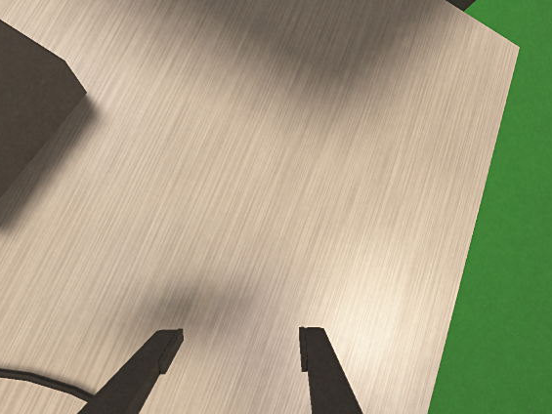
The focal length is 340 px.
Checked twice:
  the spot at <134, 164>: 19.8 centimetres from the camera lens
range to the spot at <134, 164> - 19.8 centimetres
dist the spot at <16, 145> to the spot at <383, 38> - 23.9 centimetres
